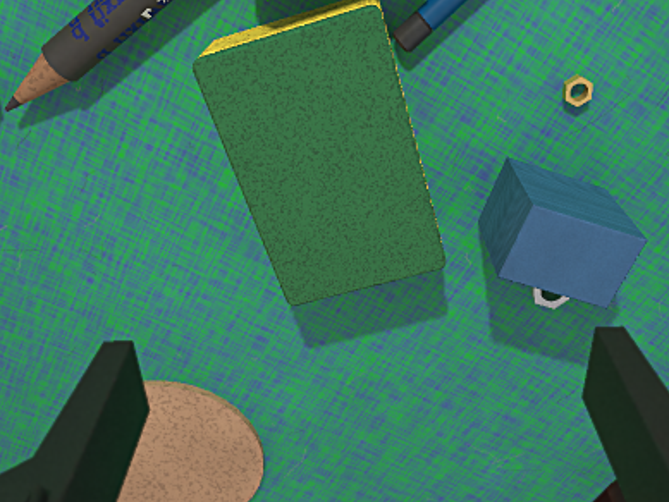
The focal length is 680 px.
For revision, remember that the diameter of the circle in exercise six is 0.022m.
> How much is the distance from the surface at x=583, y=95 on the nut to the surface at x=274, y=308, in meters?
about 0.156m
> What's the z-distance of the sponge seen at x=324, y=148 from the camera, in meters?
about 0.233m
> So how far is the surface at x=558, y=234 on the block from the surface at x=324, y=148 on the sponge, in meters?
about 0.086m
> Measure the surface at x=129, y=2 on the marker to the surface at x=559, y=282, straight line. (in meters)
about 0.176m
